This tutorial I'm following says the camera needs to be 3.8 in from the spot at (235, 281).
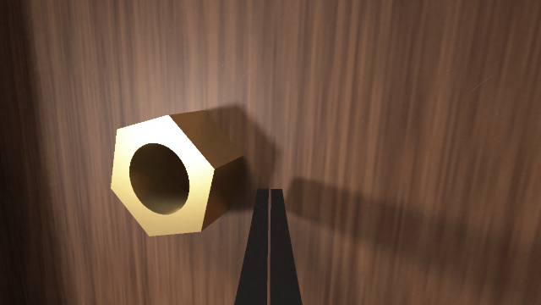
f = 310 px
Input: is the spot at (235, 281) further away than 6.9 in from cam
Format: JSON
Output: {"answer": false}
